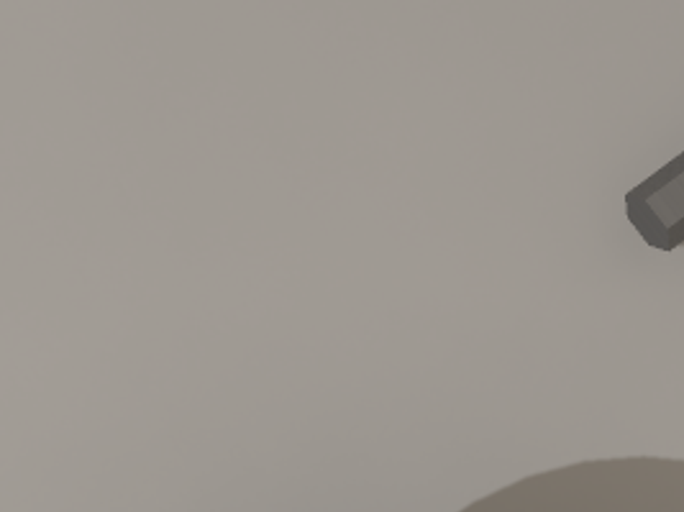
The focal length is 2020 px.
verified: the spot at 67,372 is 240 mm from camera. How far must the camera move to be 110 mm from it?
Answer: 130 mm
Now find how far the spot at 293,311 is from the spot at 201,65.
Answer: 33 mm
